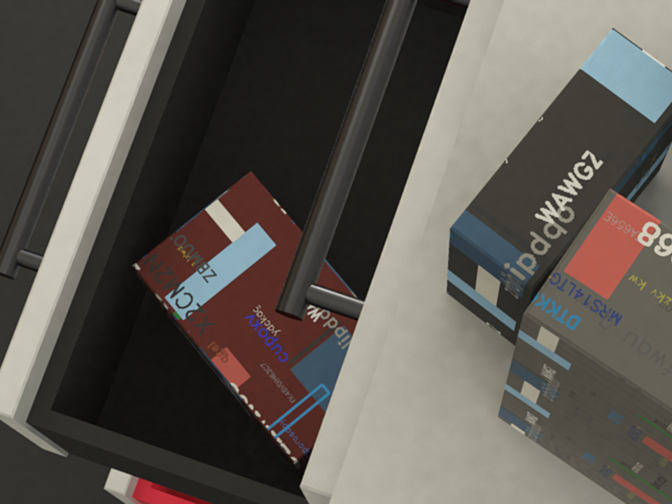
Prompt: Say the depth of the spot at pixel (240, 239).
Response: 0.871 m

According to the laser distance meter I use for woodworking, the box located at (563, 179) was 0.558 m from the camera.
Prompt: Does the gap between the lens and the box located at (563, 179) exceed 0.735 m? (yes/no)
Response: no

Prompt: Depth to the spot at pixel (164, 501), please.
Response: 1.107 m

